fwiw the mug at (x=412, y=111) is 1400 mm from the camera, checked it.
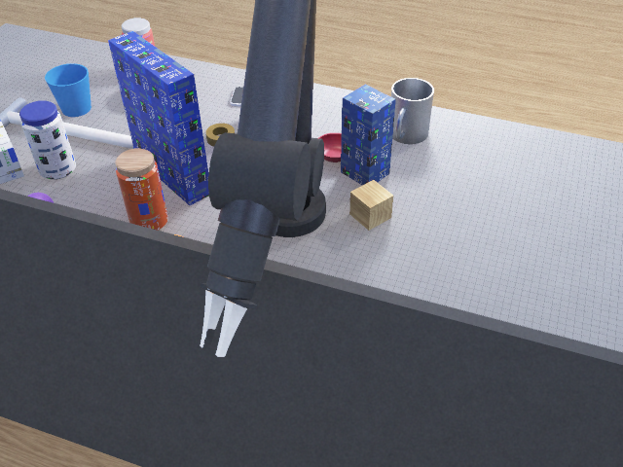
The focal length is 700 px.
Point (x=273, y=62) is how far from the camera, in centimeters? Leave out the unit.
90.9
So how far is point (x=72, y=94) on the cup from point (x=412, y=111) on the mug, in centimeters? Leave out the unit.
71.8
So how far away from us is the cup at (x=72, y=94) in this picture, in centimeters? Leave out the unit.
149.3
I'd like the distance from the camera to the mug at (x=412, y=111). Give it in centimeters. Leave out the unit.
140
